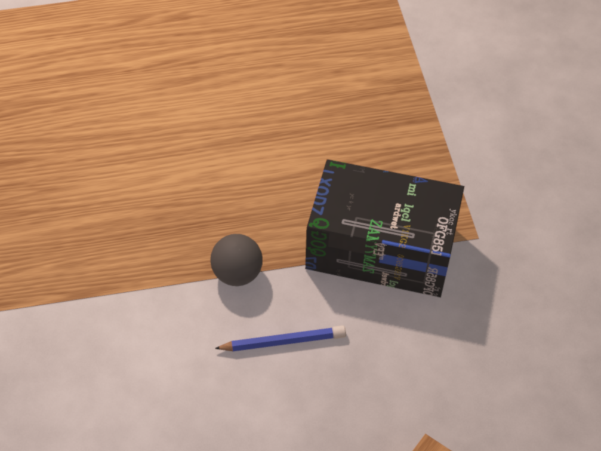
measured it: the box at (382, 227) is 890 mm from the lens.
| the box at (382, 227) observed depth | 890 mm |
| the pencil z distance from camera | 896 mm |
